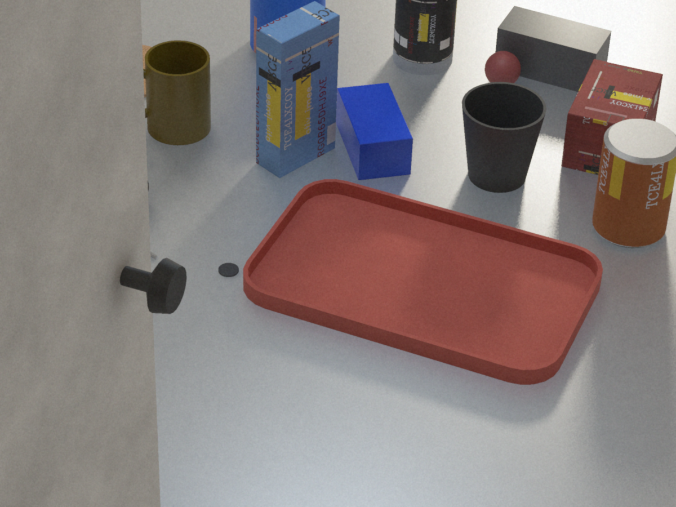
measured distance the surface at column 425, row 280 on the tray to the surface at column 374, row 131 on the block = 19.6cm
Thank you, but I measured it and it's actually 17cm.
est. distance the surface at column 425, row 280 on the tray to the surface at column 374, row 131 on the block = 17cm
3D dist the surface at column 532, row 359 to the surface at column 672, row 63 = 47.4cm
